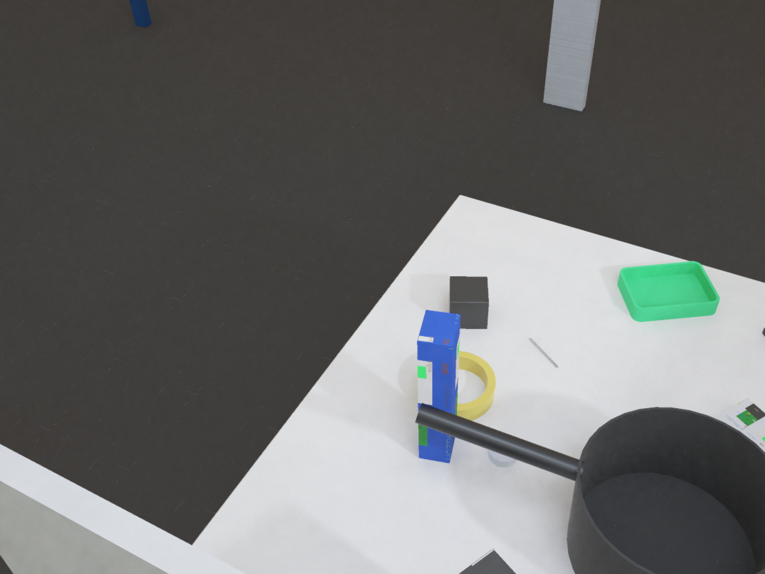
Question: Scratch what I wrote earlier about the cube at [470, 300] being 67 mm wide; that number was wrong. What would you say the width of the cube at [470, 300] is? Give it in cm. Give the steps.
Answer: Depth ≈ 109.1 cm
Endpoints: (449, 302), (488, 302)
Size in pixels = 488 − 449 = 39 px
Focal length ≈ 840 px
True size = depth × size in pixels ÷ focal length = 109.1 × 39 ÷ 840 = 5.1 cm
